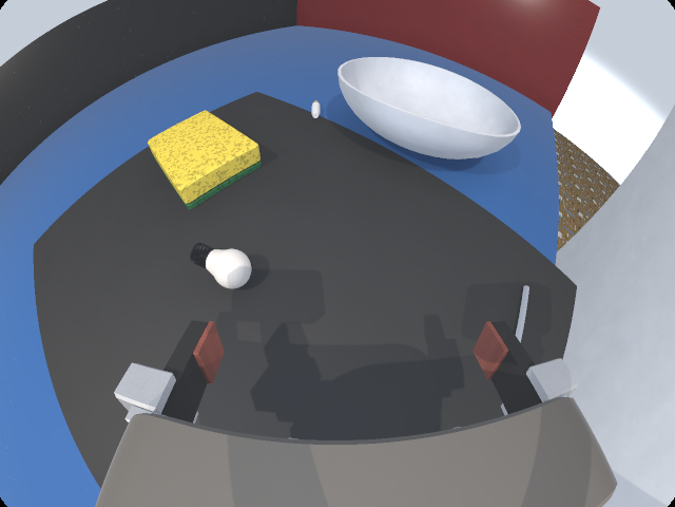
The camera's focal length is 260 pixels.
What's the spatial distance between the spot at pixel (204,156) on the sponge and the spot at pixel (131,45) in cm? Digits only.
66.1
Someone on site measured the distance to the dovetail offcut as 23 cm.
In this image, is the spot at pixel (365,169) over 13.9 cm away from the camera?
yes
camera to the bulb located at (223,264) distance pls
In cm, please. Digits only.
13.1
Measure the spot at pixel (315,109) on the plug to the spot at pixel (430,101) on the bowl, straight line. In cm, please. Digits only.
15.4
